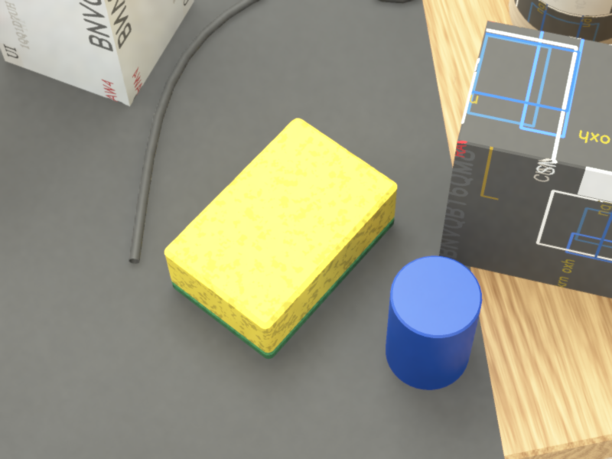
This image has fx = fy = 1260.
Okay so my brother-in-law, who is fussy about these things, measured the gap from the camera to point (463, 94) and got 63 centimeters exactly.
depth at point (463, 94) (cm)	63
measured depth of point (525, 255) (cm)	56
